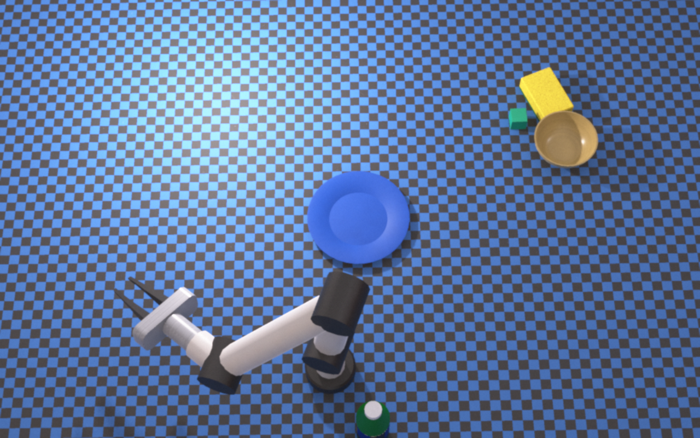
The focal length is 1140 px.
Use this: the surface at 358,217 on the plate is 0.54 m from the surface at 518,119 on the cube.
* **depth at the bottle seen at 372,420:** 2.72 m.
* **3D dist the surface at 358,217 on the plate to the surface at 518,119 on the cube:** 0.54 m.
